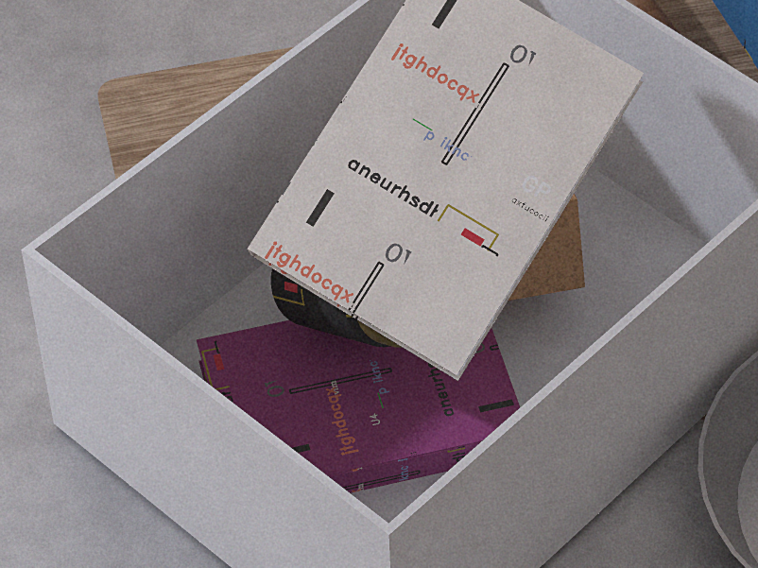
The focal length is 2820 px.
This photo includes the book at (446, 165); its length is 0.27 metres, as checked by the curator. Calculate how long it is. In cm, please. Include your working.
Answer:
Real size = 27.0 cm (as stated)
There's nothing to calculate: the length is 27.0 cm.
